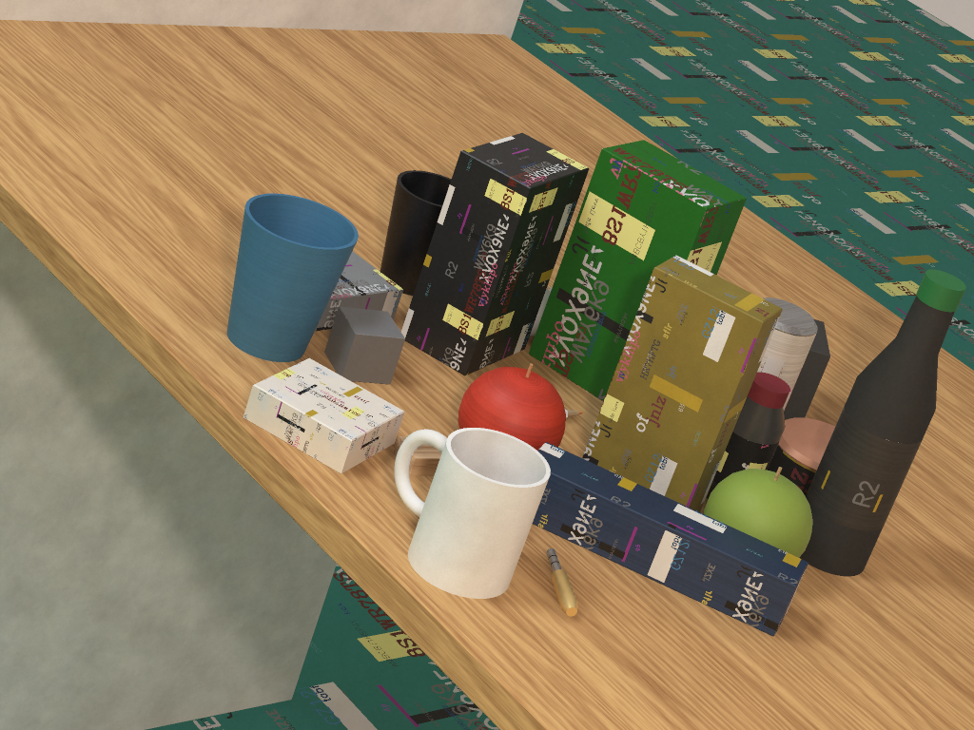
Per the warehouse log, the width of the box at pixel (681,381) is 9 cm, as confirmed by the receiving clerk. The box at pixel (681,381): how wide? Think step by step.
Actual size = 9.0 cm (as stated)
Answer: 9.0 cm
